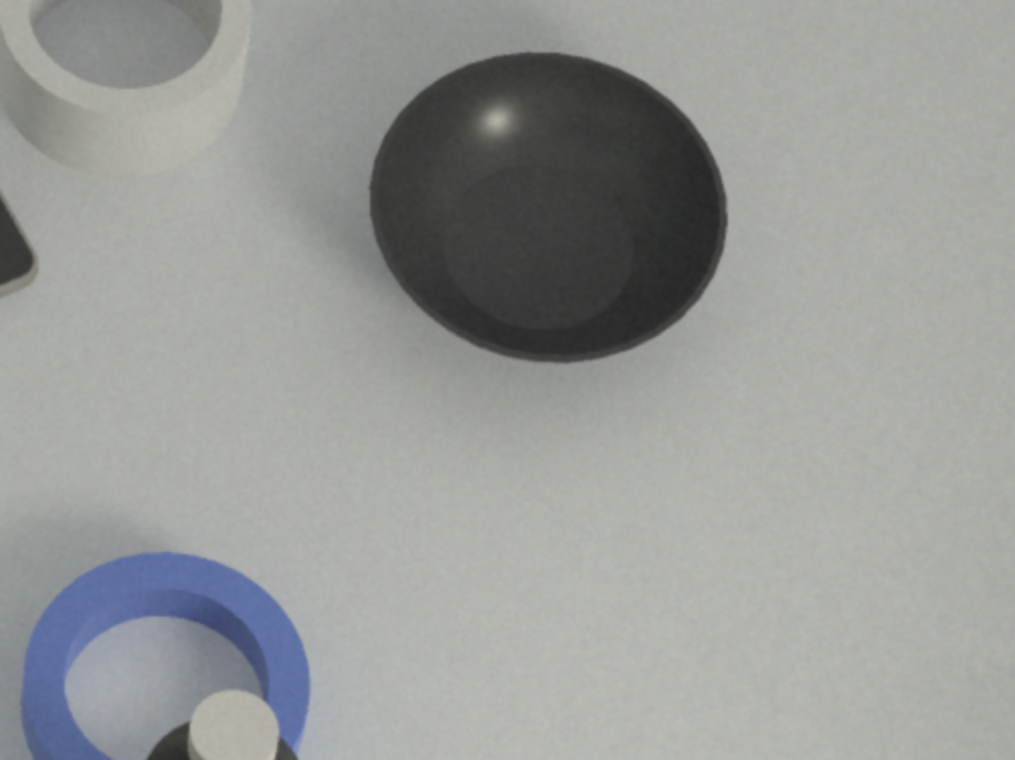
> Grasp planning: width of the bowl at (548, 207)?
About 0.14 metres
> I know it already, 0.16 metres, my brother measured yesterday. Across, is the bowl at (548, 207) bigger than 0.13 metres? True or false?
True
